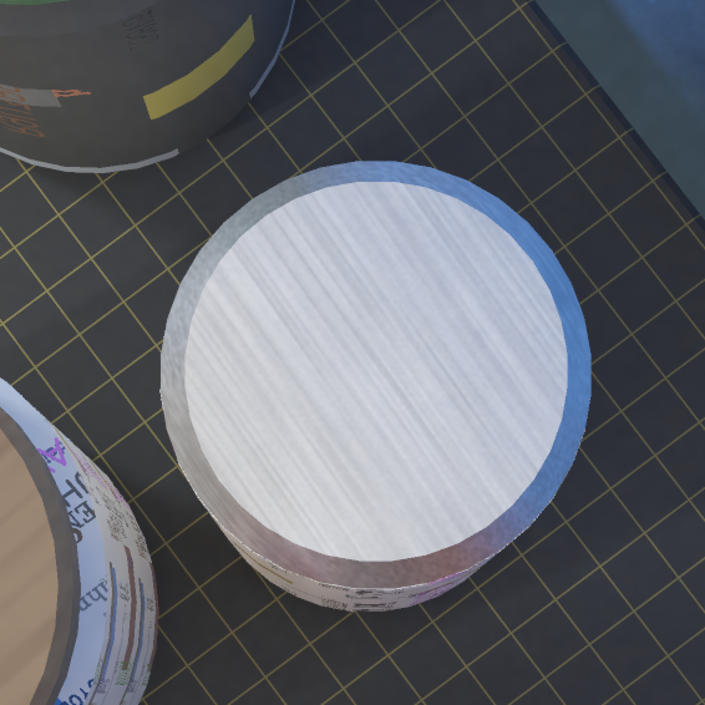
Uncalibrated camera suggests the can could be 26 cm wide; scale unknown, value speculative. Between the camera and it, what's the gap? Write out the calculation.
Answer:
Real size ≈ 6.5 cm
Edge pixels: (210, 513), (540, 238)
Size in pixels = √((540 − 210)² + (513 − 238)²) = 430 px
Focal length ≈ 2480 px
Depth = focal length × real size / size in pixels = 2480 × 6.5 / 430 = 37.5 cm
